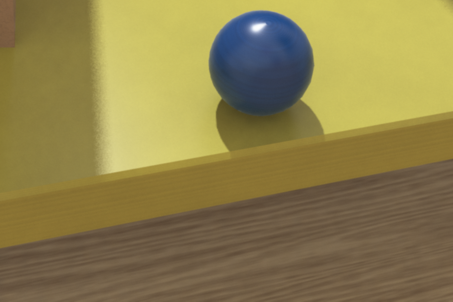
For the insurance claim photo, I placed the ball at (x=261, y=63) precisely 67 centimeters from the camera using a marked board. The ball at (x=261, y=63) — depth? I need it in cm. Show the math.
Depth ≈ 67.0 cm (your figure)
Answer: 67.0 cm
